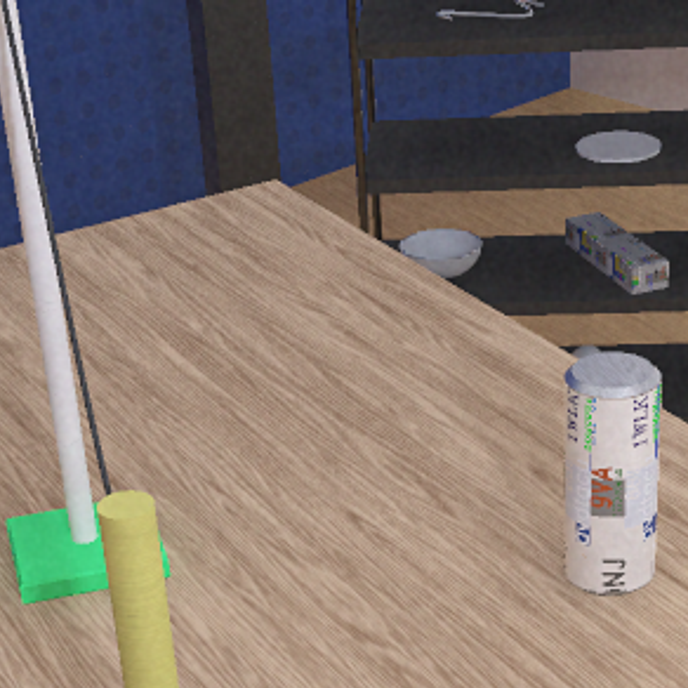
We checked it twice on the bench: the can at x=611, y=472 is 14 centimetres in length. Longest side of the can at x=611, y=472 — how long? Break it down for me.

True size ~ 14.0 cm (your figure)
No estimate is needed, so the answer is 14.0 cm.
